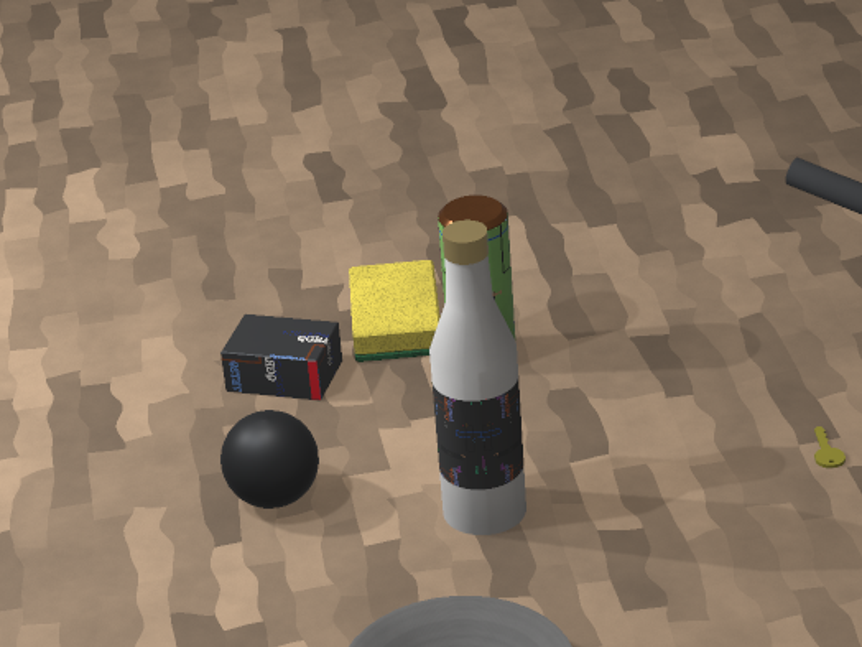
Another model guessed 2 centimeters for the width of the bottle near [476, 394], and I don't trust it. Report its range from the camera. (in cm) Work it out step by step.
Physical size ~ 5.7 cm
Opposite edges: (433, 381), (517, 374)
Size in pixels = sqrt((517 - 433)**2 + (381 - 374)**2) = 84 px
Focal length ~ 2400 px
Depth = focal length * physical size / size in pixels = 2400 * 5.7 / 84 = 162.9 cm
